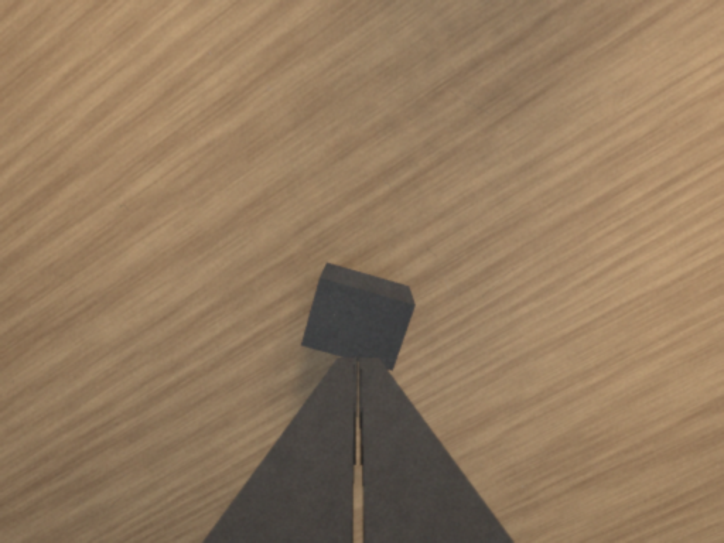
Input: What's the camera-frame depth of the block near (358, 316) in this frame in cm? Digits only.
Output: 16.9
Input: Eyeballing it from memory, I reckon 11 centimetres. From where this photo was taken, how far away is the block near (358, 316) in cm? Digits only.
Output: 16.9
